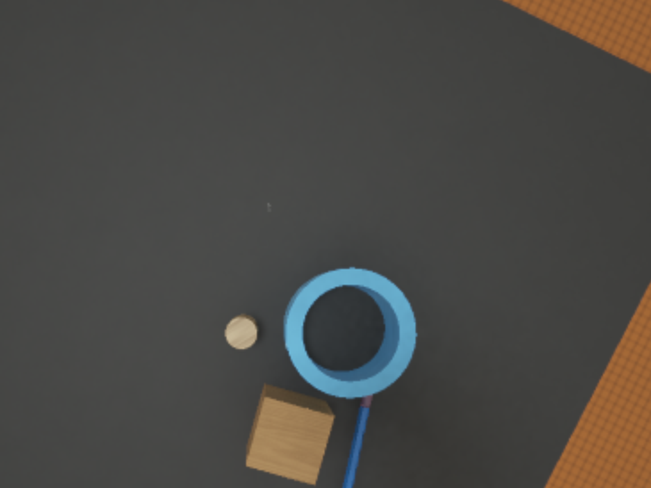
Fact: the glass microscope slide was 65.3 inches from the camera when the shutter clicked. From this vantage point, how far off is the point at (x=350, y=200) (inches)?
18.1
